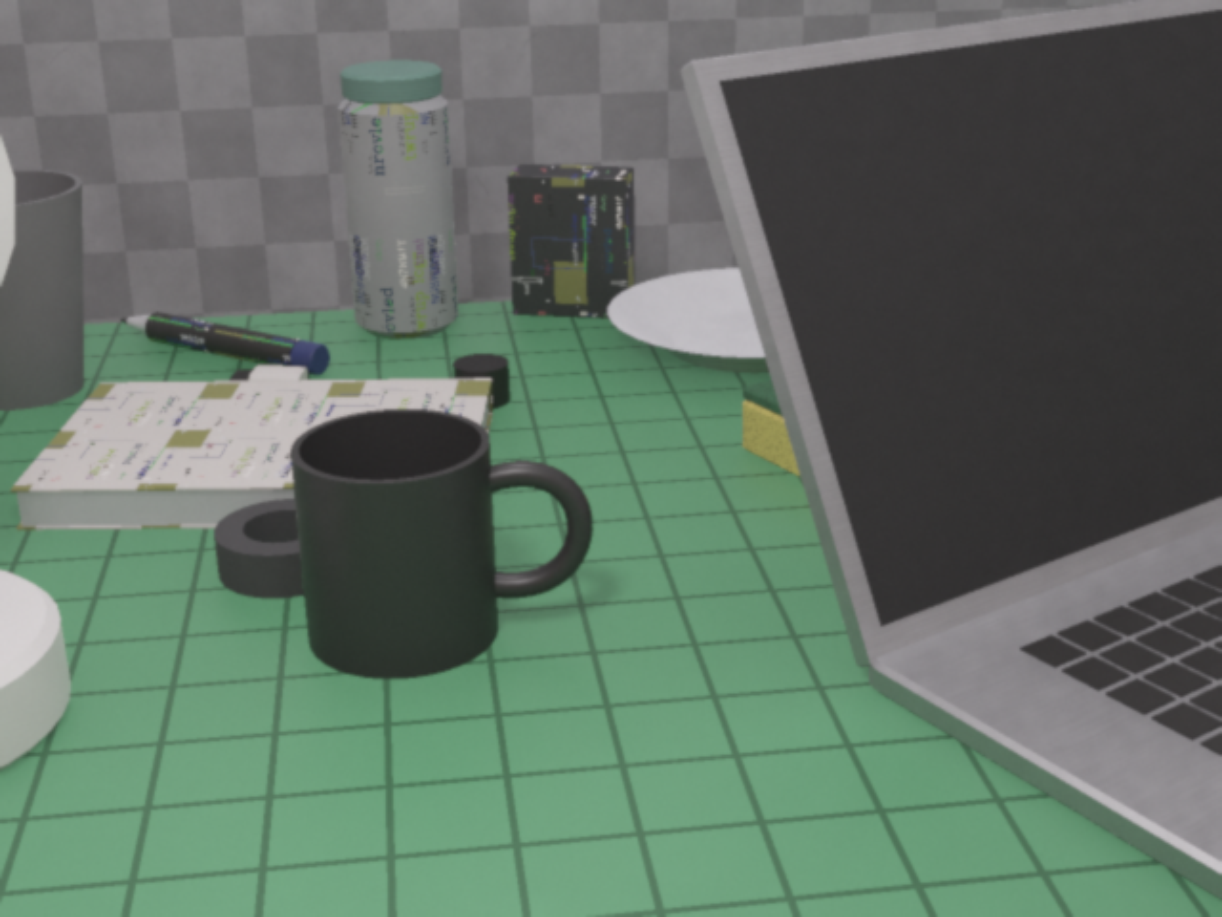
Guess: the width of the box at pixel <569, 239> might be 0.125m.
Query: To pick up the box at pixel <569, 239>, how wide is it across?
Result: 0.072m
